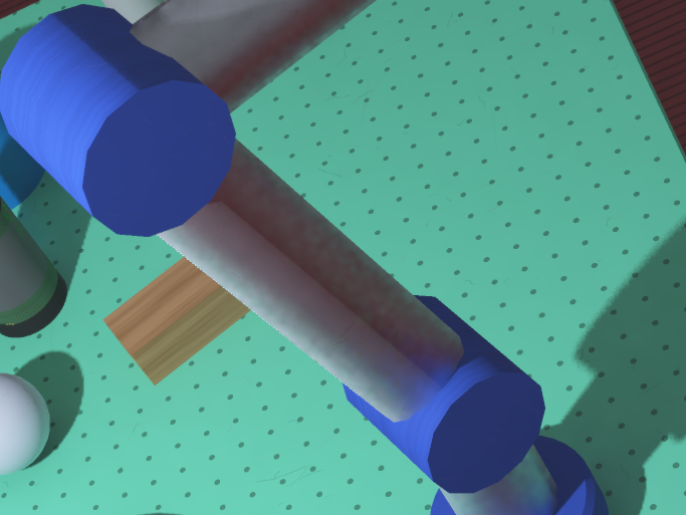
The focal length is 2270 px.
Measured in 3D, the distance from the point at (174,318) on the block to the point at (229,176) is 18.5 in.
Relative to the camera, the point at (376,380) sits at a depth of 44.6 in.
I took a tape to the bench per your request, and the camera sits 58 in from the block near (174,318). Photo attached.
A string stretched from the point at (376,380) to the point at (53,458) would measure 16.3 in.
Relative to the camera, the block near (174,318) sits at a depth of 58 in.
